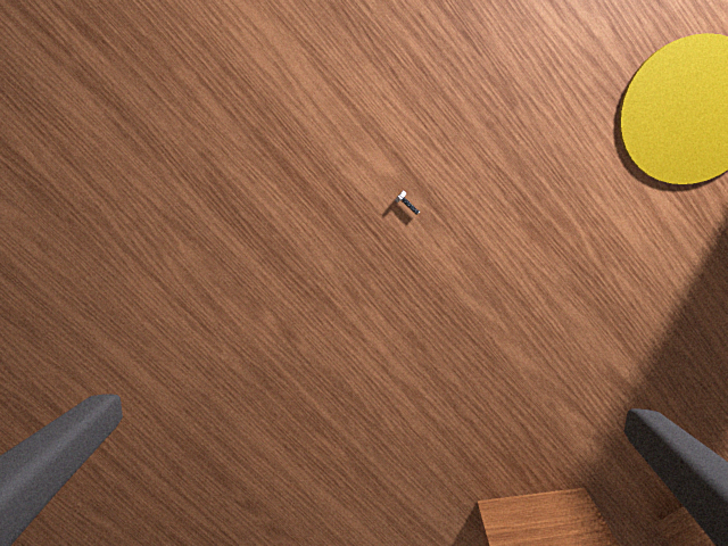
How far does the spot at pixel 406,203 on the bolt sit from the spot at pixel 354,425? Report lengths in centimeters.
about 19cm

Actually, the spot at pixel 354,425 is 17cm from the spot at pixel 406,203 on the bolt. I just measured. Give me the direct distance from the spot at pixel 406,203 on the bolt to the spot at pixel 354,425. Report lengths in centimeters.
17cm

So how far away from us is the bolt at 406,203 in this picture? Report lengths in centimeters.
about 31cm

